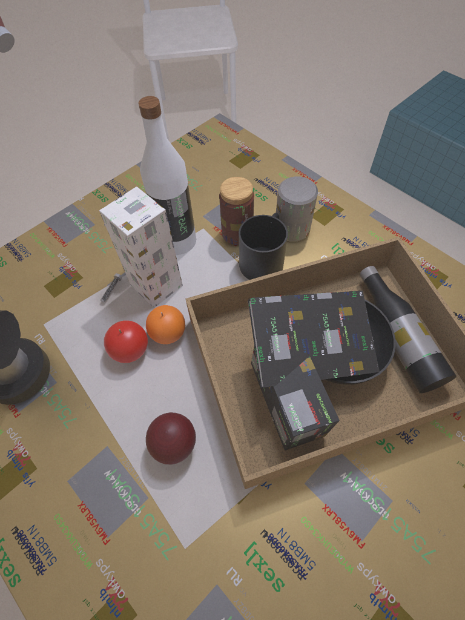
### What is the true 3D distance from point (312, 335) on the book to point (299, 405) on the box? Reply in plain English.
Approximately 109 mm.

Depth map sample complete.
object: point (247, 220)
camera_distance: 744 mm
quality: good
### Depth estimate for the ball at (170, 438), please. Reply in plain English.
569 mm.

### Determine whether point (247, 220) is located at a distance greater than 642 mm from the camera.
Yes.

